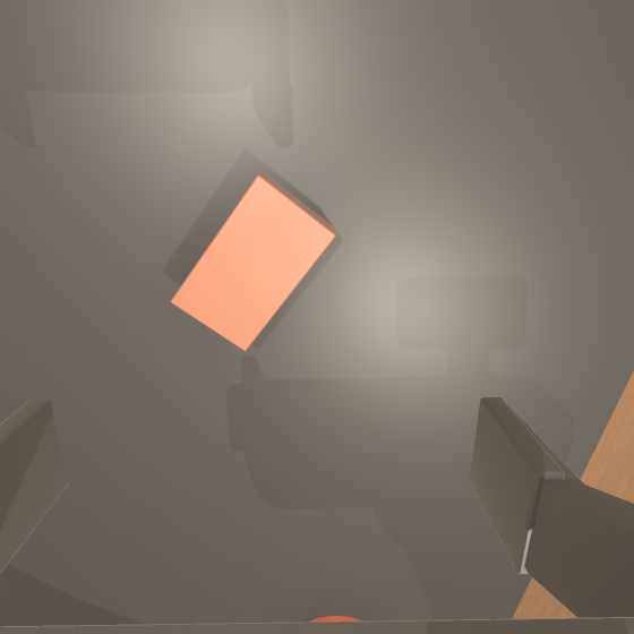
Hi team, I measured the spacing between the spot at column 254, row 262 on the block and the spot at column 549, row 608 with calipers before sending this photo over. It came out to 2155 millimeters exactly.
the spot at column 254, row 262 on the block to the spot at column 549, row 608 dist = 2155 millimeters
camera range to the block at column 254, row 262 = 293 millimeters
